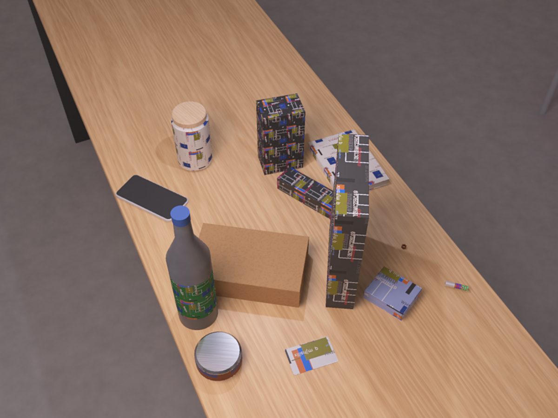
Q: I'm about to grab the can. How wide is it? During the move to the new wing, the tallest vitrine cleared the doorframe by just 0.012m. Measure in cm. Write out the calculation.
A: Distance from the camera ≈ 113.3 cm
Opposite edges: (194, 356), (242, 356)
Size in pixels = 242 - 194 = 48 px
Focal length ≈ 640 px
Real size = distance from the camera * size in pixels / focal length = 113.3 * 48 / 640 = 8.5 cm
